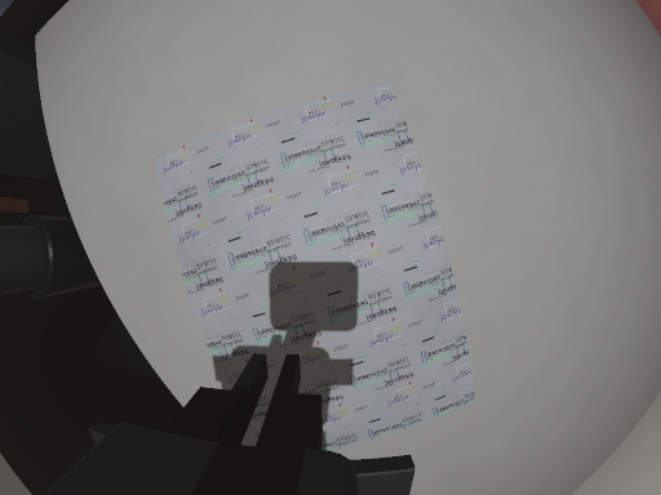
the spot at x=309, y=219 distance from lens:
8.6 inches
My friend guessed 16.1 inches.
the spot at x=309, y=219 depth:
8.6 inches
